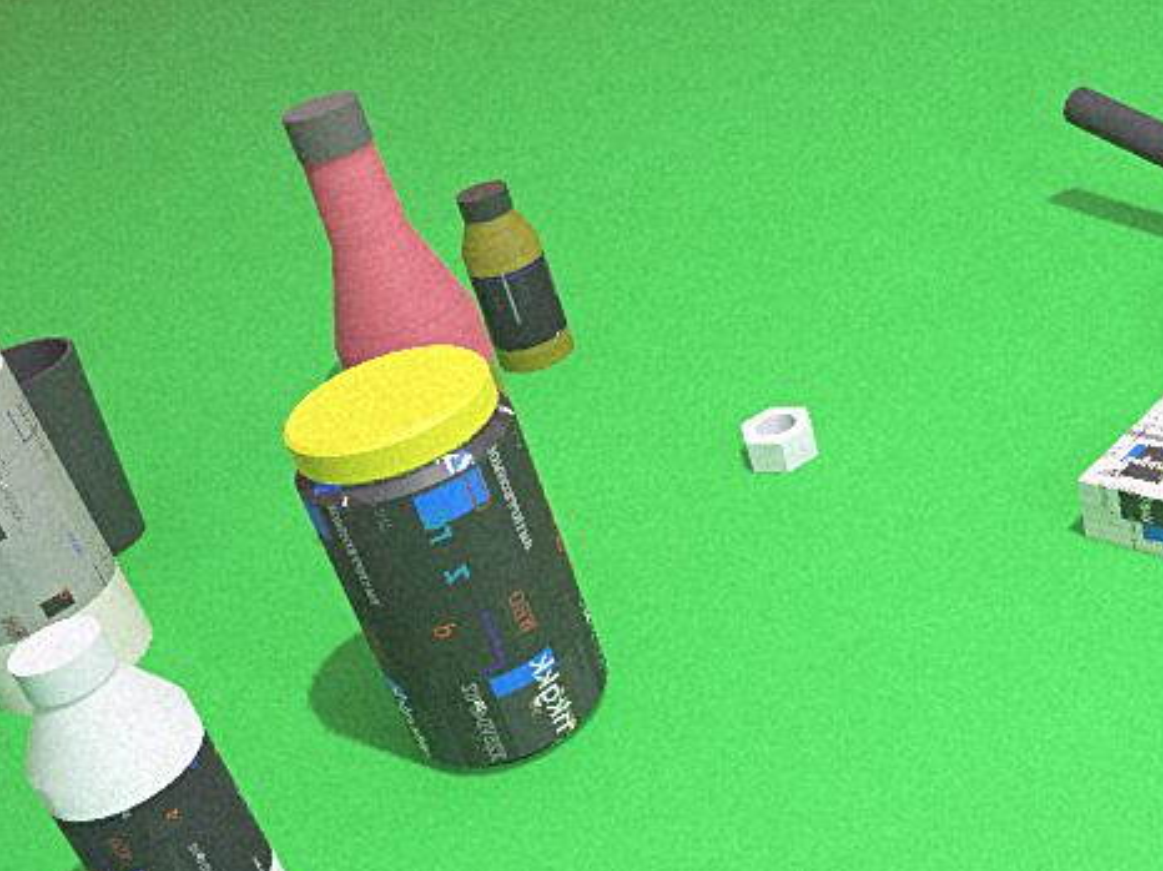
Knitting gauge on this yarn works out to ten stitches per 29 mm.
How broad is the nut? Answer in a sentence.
The span of the nut from edge to edge is 32 mm.
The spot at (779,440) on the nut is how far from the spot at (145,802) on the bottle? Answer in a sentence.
The direct distance between the spot at (145,802) on the bottle and the spot at (779,440) on the nut works out to 329 mm.
